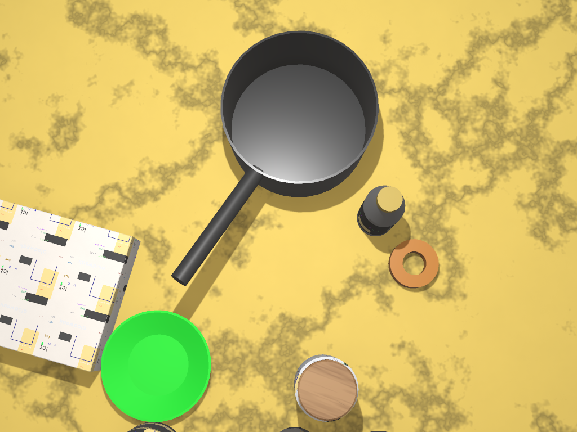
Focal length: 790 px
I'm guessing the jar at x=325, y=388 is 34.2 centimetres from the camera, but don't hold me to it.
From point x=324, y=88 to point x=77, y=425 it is 57 centimetres.
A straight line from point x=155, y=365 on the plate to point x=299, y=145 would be 35.9 centimetres long.
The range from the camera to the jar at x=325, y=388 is 92.8 centimetres.
